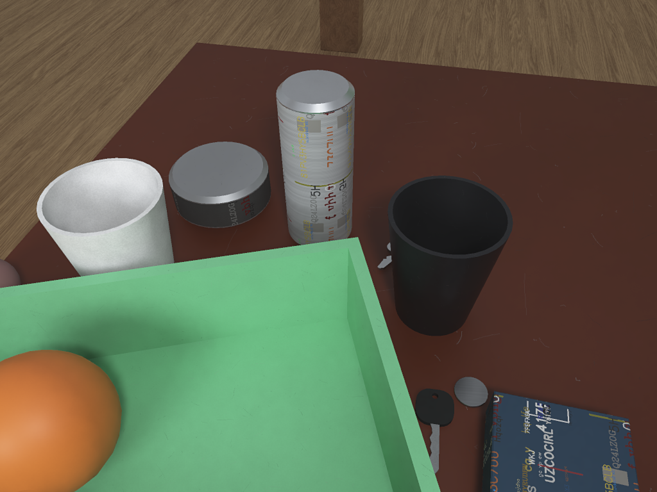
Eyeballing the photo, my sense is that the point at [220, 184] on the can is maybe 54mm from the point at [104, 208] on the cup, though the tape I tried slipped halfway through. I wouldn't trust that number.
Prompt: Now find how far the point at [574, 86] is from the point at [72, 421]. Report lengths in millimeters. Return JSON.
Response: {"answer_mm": 601}

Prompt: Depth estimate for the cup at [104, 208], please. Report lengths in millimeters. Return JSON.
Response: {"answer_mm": 381}

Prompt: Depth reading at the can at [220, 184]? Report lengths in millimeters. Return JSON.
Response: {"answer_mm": 449}

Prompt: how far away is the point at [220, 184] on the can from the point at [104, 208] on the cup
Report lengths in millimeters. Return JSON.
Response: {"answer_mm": 98}

